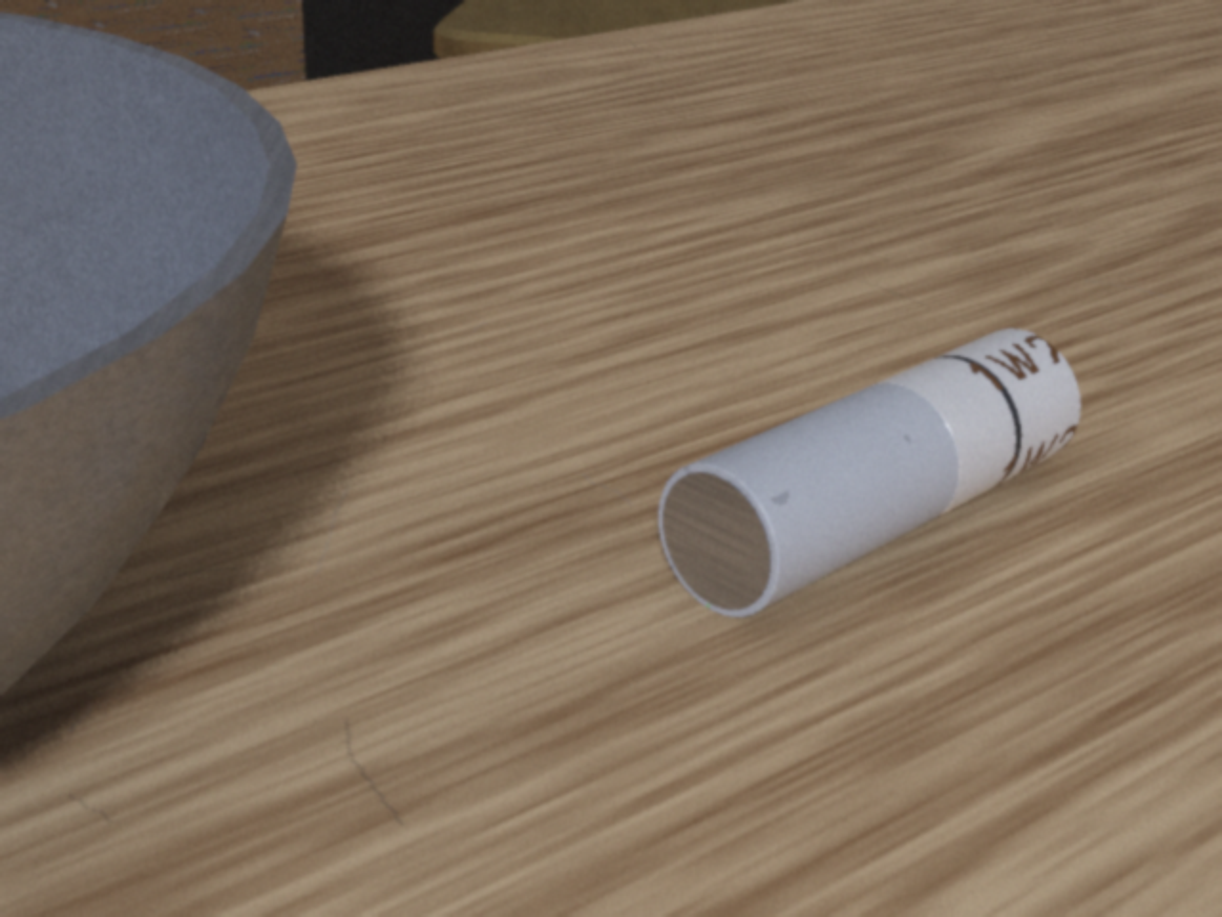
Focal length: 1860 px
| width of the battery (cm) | 2 |
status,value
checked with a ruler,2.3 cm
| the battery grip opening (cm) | 2.3 |
